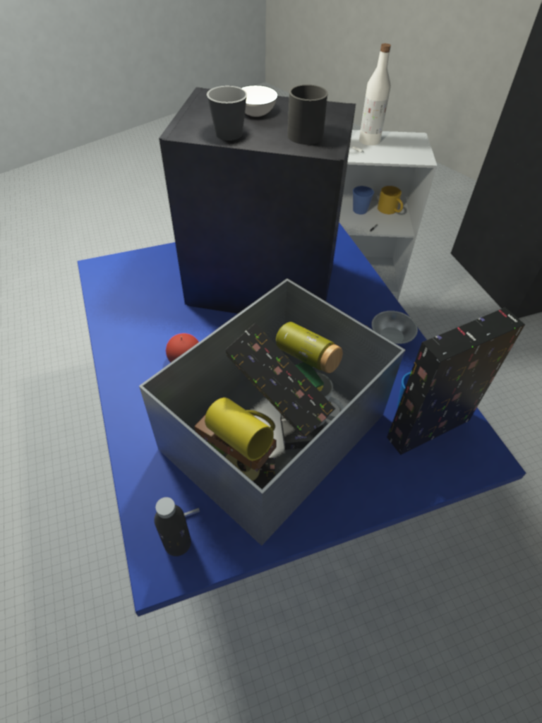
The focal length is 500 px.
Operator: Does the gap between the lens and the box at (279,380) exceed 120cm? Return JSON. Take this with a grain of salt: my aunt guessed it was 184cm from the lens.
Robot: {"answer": false}
